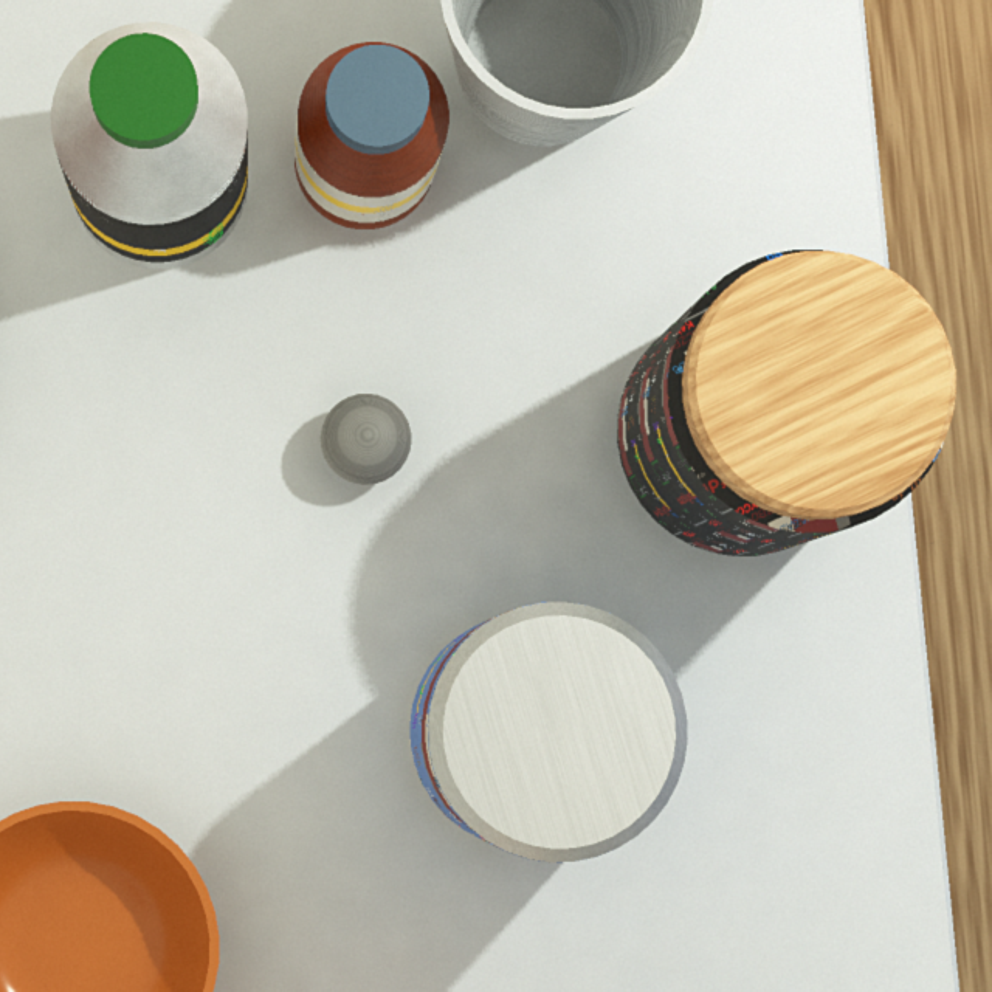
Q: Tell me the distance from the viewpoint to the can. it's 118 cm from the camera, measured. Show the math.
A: Distance from the camera ≈ 118.0 cm, as given
So the depth is 118.0 cm.
